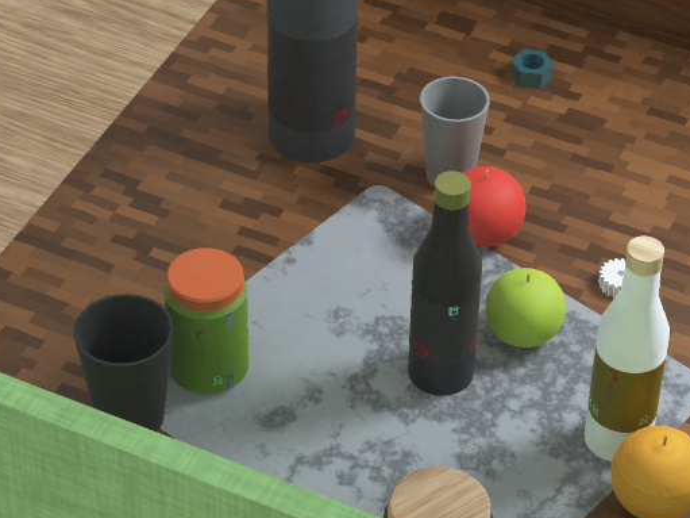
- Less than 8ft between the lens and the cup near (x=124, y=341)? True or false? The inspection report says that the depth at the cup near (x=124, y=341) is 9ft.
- False
